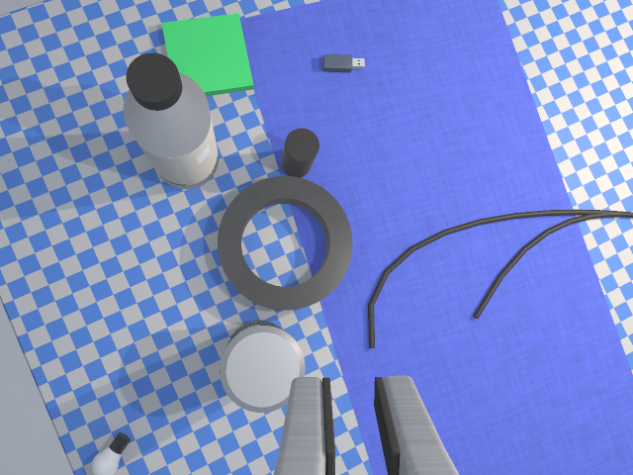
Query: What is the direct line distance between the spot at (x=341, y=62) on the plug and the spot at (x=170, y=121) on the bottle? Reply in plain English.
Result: About 216 mm.
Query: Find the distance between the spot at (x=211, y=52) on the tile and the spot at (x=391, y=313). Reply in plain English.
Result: Somewhere around 286 mm.
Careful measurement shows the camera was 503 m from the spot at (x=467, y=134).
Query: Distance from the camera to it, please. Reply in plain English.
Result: About 503 mm, going by the photo. Is 503 m a typo?
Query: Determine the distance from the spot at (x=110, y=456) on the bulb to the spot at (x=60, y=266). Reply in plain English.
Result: Straight line: 160 mm.
